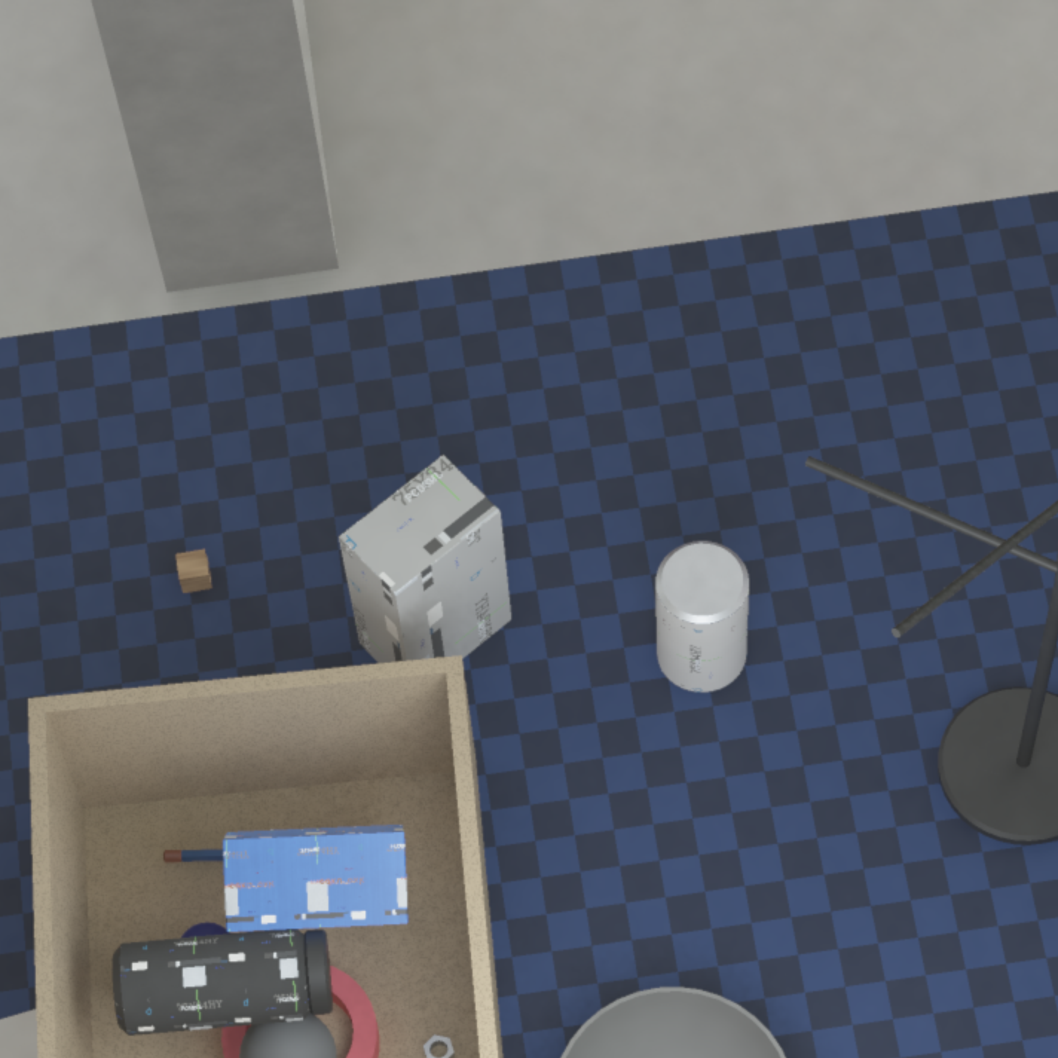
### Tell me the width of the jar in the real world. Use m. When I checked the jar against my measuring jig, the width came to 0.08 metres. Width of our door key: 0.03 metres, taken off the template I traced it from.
0.08 metres

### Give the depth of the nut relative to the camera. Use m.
3.08 metres

